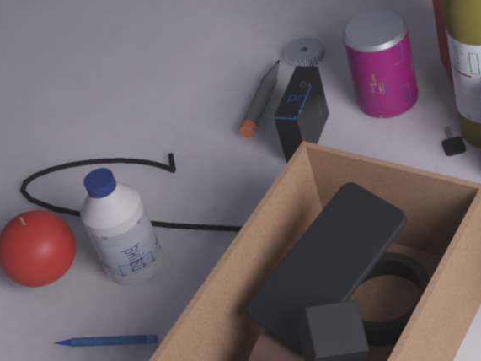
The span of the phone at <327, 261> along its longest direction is 6.2 inches.
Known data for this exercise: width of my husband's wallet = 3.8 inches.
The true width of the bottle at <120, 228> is 2.4 inches.
